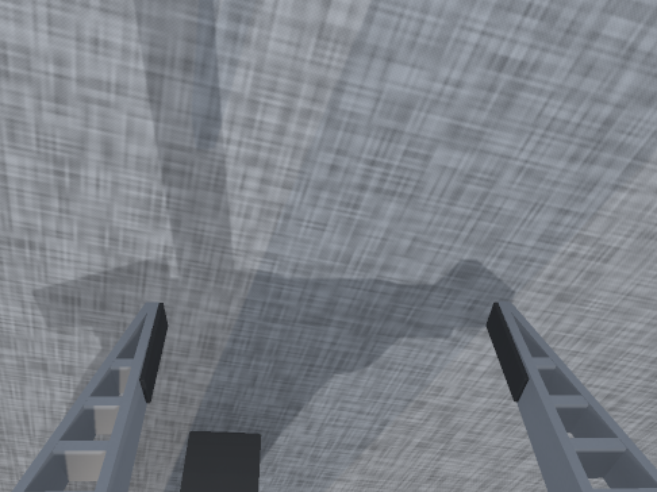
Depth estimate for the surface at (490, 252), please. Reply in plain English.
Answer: Somewhere near 153 millimetres.
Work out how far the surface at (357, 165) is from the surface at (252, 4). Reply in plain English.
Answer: Approximately 45 millimetres.
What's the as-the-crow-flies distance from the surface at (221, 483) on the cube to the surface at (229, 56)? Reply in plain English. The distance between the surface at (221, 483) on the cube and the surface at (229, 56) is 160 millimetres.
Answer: I get 160 millimetres.
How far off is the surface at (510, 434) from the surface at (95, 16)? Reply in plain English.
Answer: It comes to 215 millimetres.
